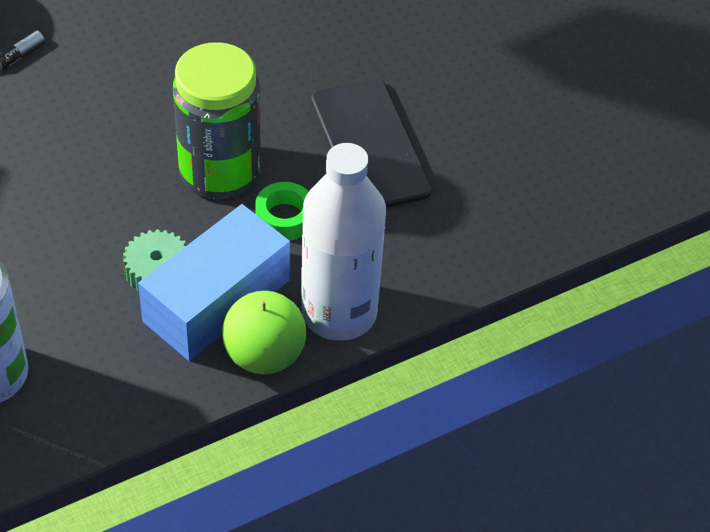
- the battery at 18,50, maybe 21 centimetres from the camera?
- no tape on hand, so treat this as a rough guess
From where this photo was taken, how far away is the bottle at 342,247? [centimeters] The depth at the bottle at 342,247 is 116.6 centimetres.
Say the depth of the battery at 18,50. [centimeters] The battery at 18,50 has a depth from the camera of 142.8 centimetres.
